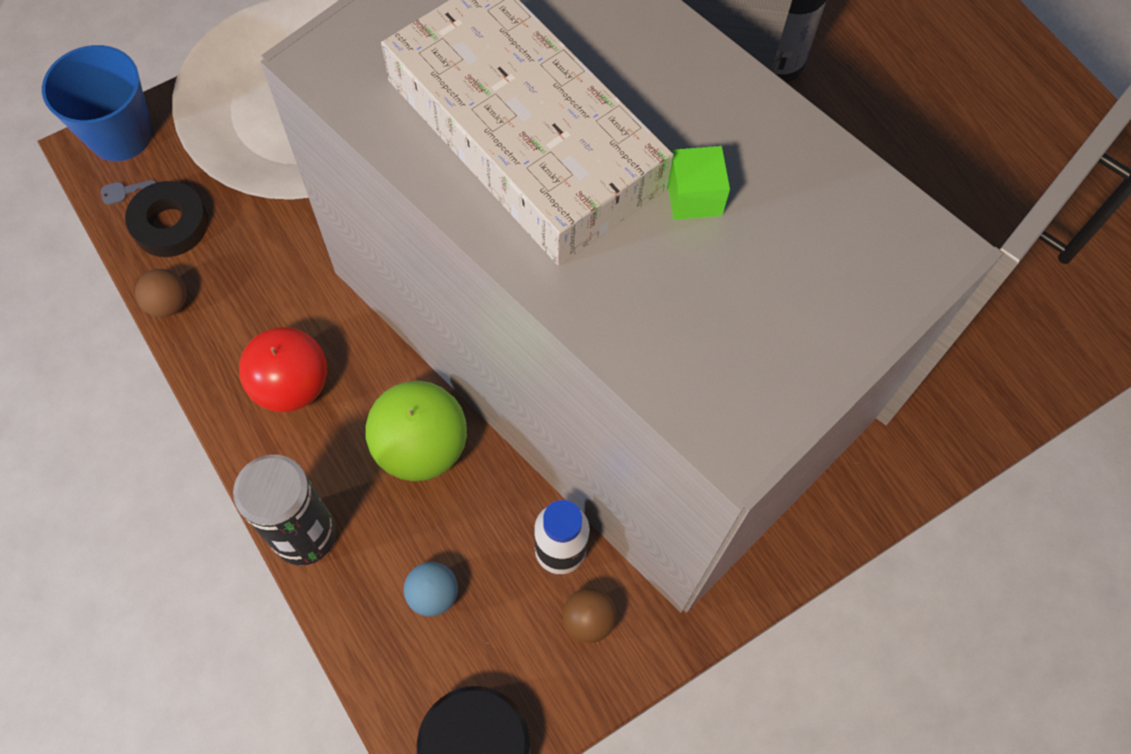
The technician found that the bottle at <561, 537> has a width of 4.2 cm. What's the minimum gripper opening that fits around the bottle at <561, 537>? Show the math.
Actual size ≈ 4.2 cm (from the question)
There's nothing to calculate: the width is 4.2 cm.
